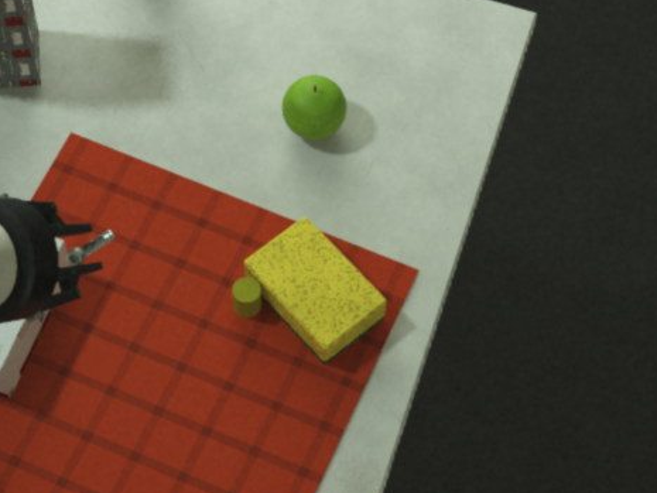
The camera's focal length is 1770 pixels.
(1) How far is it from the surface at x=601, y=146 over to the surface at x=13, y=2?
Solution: Roughly 129 cm.
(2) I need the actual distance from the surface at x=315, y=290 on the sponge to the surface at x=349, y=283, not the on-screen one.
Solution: Roughly 3 cm.
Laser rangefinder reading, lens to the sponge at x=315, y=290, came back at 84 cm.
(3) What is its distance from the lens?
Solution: 84 cm.
